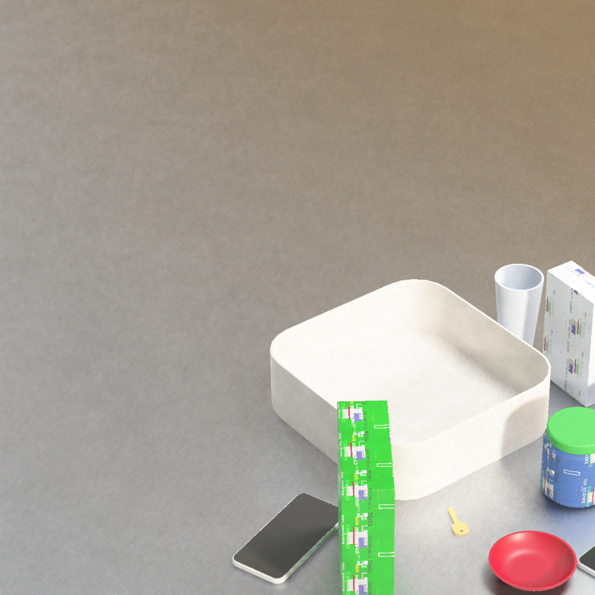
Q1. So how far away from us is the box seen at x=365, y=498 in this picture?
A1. 237 cm

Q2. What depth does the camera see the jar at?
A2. 260 cm

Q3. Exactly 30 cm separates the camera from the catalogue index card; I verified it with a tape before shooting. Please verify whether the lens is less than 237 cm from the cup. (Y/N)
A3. N

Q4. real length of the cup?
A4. 10 cm

